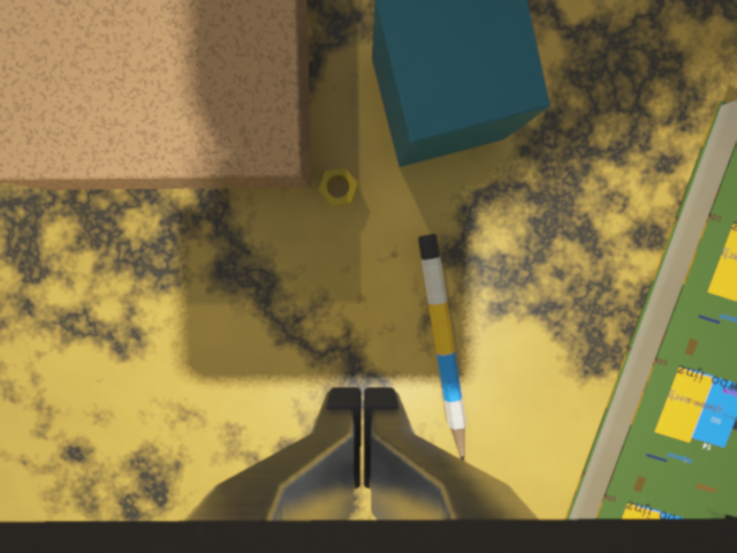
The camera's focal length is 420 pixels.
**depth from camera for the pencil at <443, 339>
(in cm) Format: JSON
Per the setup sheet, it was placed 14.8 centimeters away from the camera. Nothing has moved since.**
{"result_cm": 14.8}

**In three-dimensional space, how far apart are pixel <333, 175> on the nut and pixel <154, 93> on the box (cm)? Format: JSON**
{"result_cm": 5.7}

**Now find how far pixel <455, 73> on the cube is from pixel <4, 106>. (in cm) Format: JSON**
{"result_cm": 12.7}

